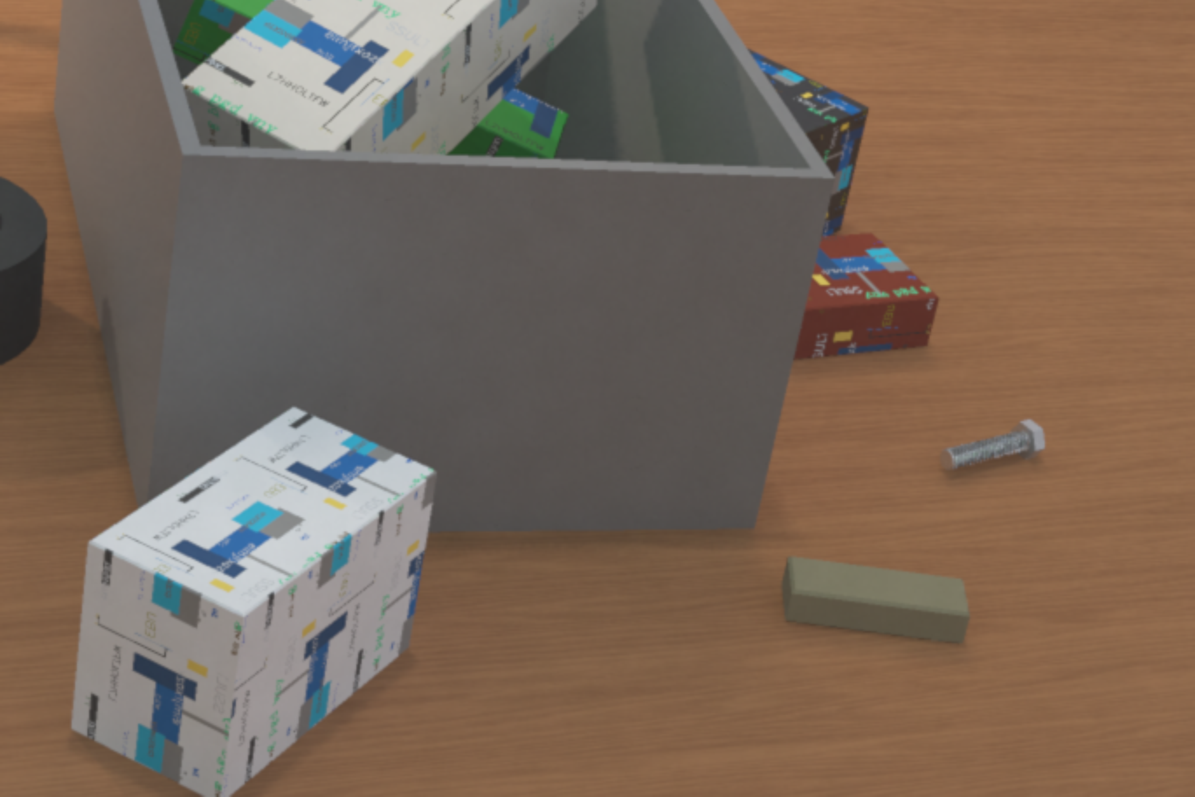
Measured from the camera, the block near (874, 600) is 1158 mm away.
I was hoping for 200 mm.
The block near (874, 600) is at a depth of 1158 mm.
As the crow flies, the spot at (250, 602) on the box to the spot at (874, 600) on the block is 296 mm.
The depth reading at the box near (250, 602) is 962 mm.
